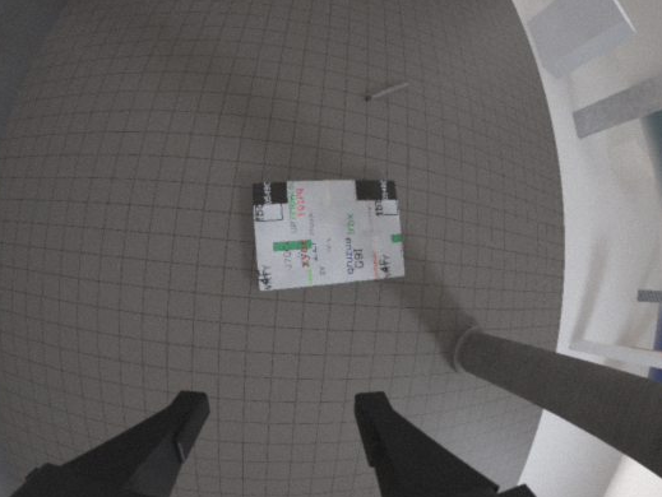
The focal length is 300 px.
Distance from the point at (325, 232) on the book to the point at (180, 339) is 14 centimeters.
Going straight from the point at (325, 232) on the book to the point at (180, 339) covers 14 centimeters.
